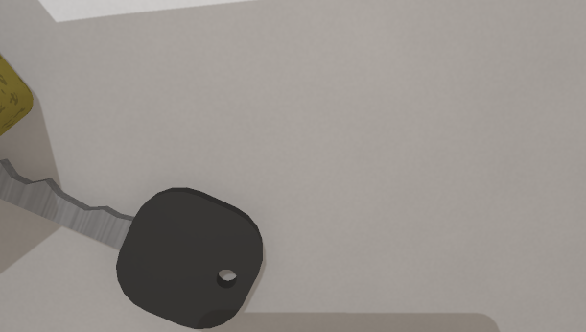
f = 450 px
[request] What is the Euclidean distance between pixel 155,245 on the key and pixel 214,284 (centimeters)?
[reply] roughly 1.4 centimeters
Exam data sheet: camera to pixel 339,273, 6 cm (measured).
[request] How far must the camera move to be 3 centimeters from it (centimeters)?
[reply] 3 centimeters
